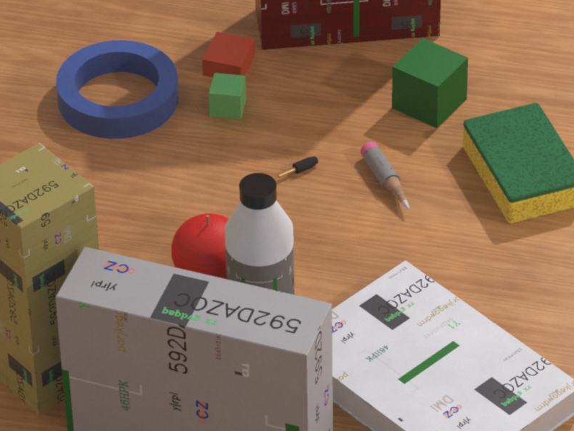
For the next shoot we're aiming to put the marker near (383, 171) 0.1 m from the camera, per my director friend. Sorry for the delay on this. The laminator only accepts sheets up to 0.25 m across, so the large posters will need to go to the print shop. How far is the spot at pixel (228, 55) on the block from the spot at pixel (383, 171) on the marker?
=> roughly 0.2 m
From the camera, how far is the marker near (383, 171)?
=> roughly 2.7 m
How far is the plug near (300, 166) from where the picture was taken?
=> roughly 2.7 m
